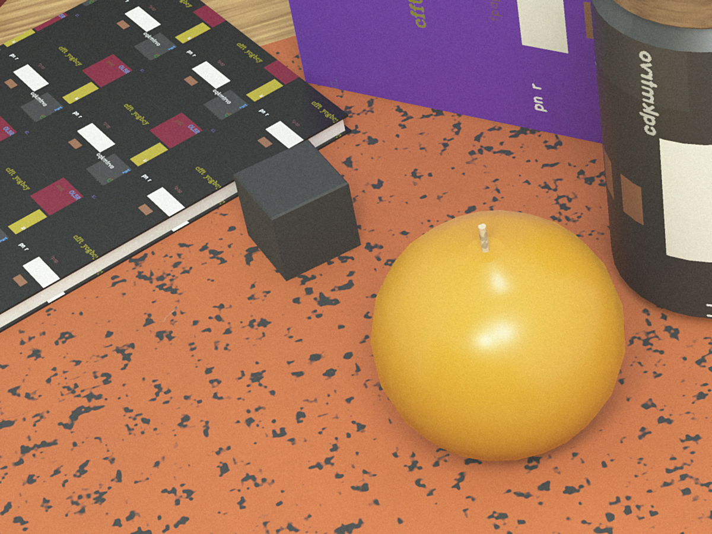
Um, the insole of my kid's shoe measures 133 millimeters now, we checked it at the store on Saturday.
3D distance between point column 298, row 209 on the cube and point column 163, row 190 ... 78 millimeters
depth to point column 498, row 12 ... 768 millimeters
